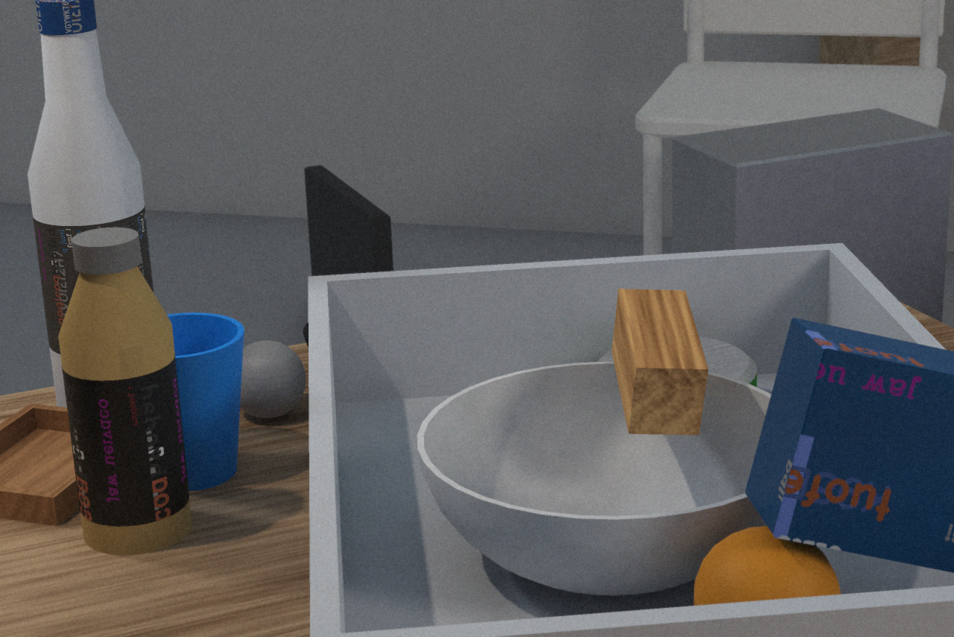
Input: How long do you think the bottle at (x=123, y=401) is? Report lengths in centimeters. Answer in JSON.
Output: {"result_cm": 15.4}
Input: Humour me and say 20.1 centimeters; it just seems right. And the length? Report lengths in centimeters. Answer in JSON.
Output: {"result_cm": 15.4}
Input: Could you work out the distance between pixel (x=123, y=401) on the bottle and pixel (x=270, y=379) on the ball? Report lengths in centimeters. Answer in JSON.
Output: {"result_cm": 15.8}
